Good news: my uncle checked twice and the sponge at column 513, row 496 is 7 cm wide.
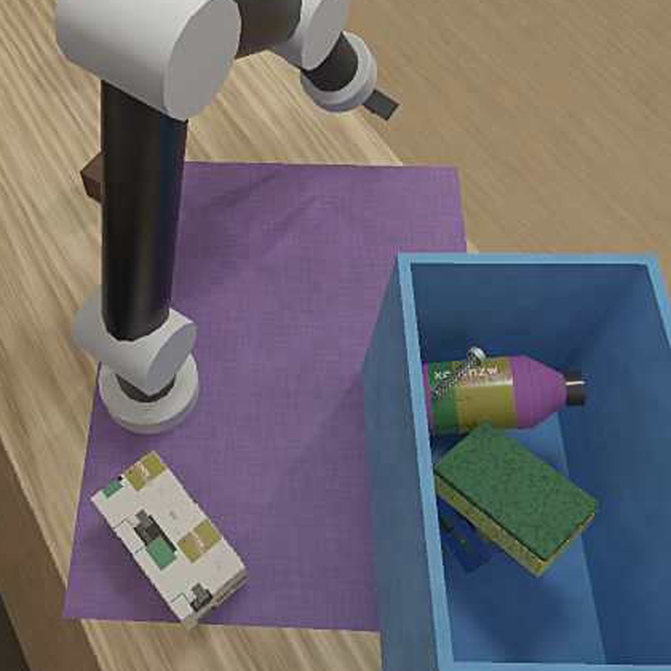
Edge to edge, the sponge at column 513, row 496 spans 7 cm.
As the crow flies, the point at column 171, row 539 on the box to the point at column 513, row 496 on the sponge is 27.4 cm.
